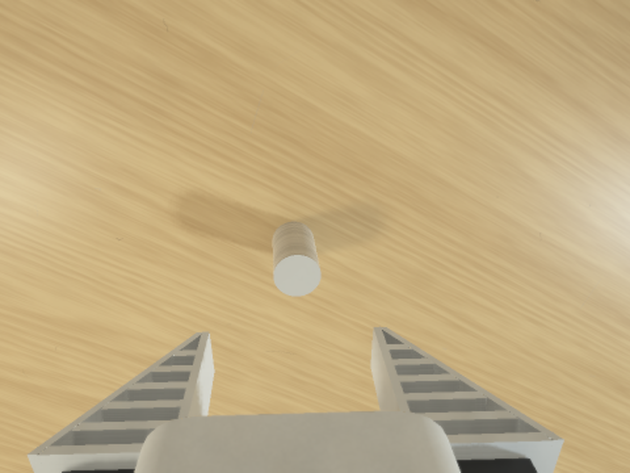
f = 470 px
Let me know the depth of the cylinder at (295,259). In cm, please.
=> ~24.7 cm
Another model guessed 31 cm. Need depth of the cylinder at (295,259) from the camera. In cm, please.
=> ~24.7 cm
